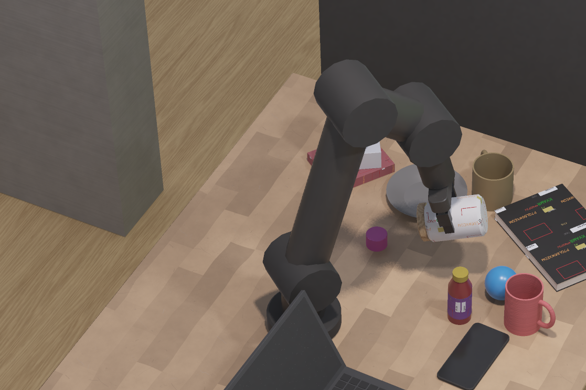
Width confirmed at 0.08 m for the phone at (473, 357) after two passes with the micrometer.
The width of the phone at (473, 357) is 0.08 m.
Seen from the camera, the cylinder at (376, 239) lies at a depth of 4.55 m.
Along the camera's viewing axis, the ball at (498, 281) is 4.41 m out.
